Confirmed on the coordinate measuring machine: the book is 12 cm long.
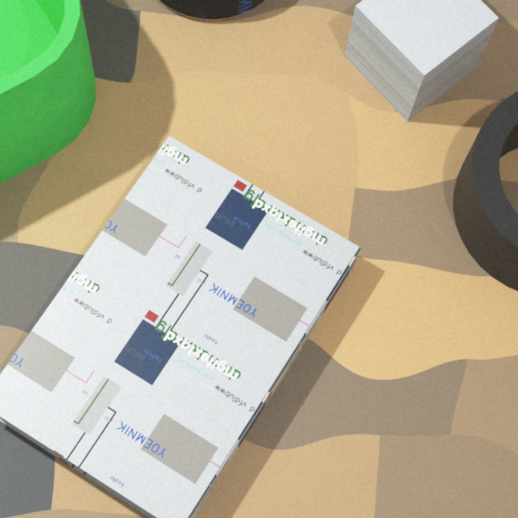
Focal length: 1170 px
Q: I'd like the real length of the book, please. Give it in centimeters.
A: 12 cm.
